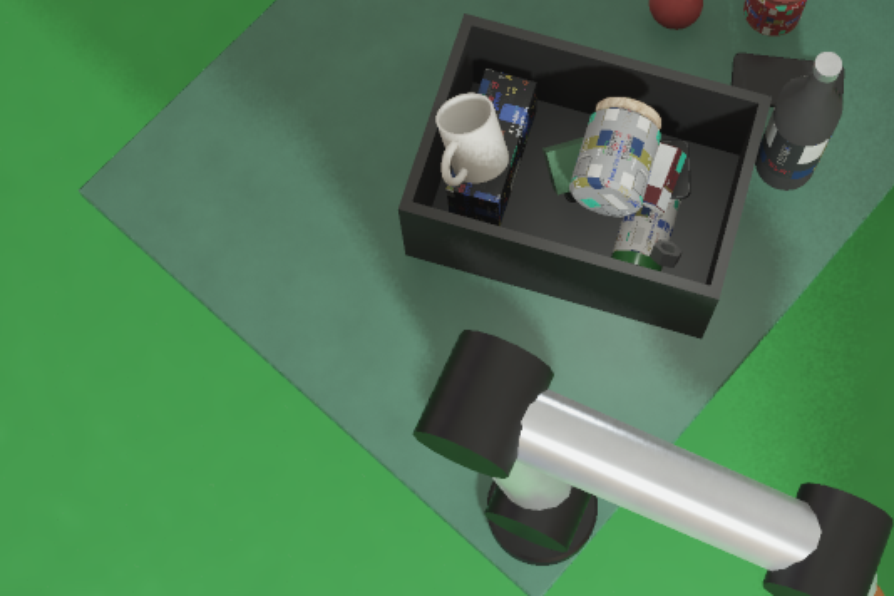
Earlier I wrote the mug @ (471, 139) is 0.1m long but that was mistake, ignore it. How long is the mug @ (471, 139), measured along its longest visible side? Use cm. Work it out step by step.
Depth ≈ 197.4 cm
Edge pixels: (464, 94), (478, 181)
Size in the image = √((478 − 464)² + (181 − 94)²) = 88 px
Focal length ≈ 1680 px
Real size = depth × size in the image ÷ focal length = 197.4 × 88 ÷ 1680 = 10.3 cm
